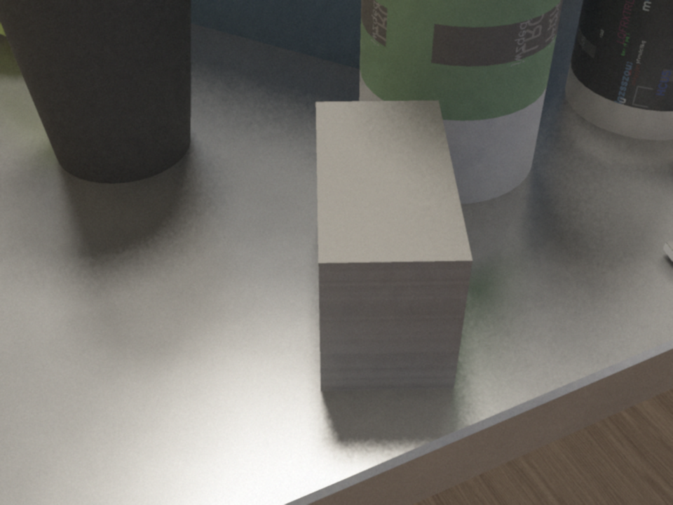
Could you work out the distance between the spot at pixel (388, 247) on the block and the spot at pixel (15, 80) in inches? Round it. 10 in
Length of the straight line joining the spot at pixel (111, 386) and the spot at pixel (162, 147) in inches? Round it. 5 in
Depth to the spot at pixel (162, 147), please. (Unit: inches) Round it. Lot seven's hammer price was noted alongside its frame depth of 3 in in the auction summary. 14 in
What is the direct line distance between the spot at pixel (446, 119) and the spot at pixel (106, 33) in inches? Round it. 5 in
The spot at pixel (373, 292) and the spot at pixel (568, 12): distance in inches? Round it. 12 in
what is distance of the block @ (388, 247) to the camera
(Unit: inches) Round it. 10 in
